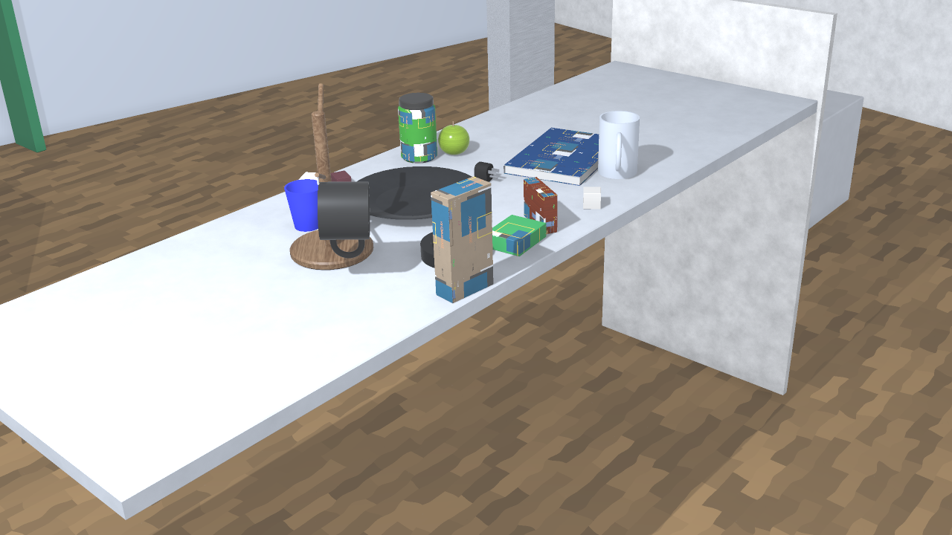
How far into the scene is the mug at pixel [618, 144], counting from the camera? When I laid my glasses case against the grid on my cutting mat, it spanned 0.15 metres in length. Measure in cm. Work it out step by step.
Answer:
True size ~ 13.6 cm
Edge pixels: (616, 178), (620, 111)
Apparent size = sqrt((620 - 616)**2 + (178 - 111)**2) = 67 px
Focal length ~ 1020 px
Depth = focal length * true size / apparent size = 1020 * 13.6 / 67 = 207.0 cm
